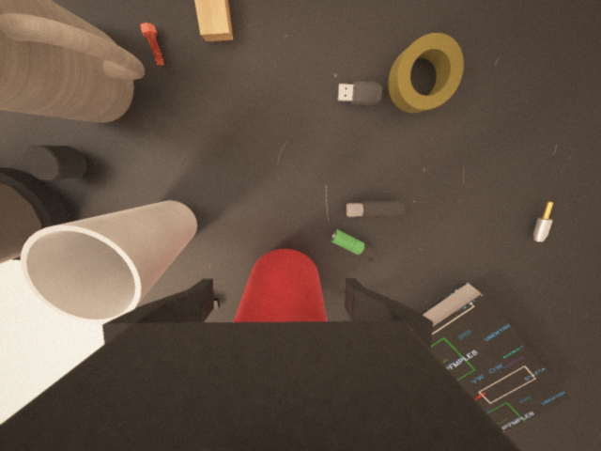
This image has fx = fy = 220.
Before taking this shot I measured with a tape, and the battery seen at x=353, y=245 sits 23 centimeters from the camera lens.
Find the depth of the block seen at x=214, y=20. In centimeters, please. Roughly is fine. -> Around 17 centimeters
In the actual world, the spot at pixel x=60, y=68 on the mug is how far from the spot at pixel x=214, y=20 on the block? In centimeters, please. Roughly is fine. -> Around 11 centimeters
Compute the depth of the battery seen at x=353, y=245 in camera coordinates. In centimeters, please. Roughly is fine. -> 23 centimeters
